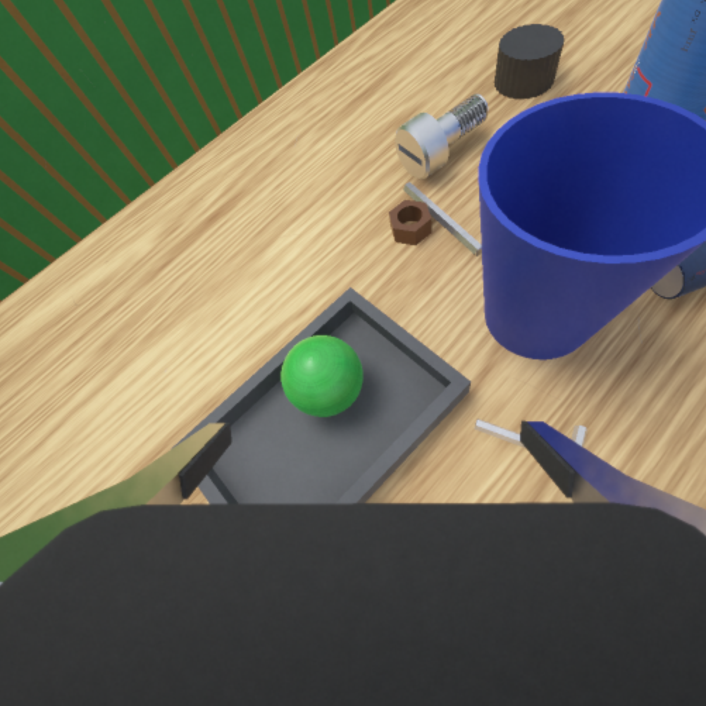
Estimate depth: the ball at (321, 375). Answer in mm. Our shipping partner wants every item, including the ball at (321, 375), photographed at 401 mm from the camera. About 184 mm.
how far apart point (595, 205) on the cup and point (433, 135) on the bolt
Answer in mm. I get 121 mm.
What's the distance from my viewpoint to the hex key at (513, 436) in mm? 191 mm or so.
